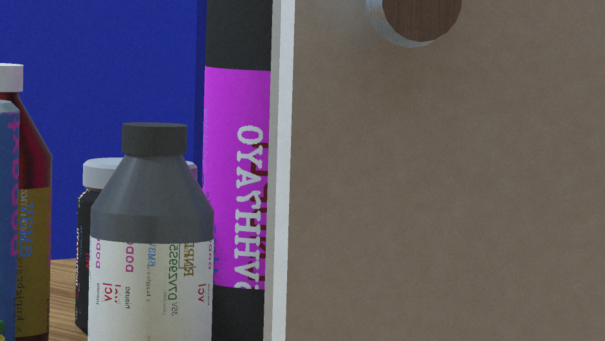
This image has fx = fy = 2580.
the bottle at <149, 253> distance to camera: 45.9 inches.
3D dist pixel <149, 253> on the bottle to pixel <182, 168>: 1.7 inches.
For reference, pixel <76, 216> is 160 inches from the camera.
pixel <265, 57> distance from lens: 55.2 inches.
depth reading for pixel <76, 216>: 160 inches.
